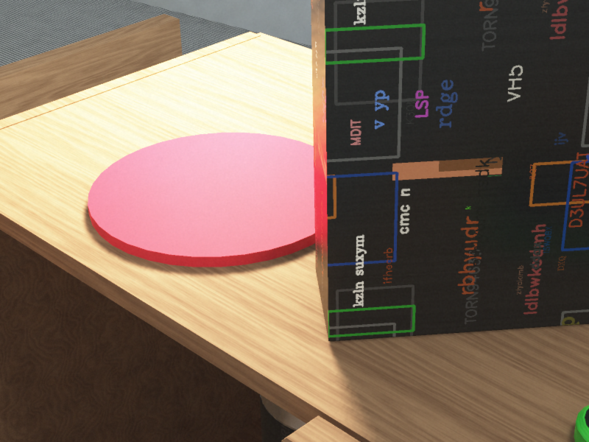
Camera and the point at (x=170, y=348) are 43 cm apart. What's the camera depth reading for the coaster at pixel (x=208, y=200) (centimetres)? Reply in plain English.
29.1 cm from the camera.
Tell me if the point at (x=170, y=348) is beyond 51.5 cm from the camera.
no
